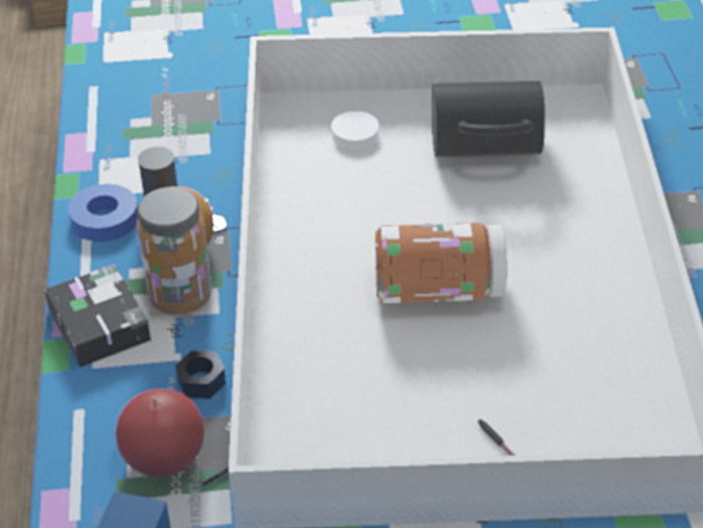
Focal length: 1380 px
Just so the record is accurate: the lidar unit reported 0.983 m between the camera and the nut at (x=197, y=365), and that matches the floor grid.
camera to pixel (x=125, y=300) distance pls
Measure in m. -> ~1.01 m
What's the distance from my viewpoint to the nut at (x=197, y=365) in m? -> 0.983 m
